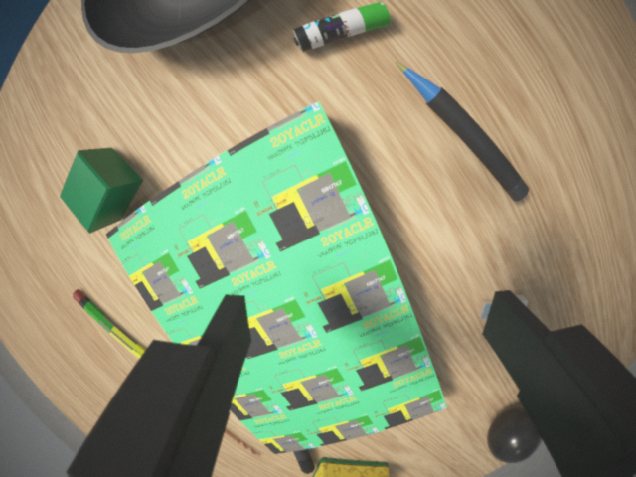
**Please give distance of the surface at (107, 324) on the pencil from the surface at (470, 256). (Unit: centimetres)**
27

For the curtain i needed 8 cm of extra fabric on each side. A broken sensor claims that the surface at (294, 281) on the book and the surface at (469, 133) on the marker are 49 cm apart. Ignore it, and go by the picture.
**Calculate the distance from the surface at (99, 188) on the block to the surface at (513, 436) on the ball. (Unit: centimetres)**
35

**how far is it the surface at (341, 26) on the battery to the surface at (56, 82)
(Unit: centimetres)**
22

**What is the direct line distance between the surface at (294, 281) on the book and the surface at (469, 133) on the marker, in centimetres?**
12

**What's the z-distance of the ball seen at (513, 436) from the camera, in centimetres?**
17

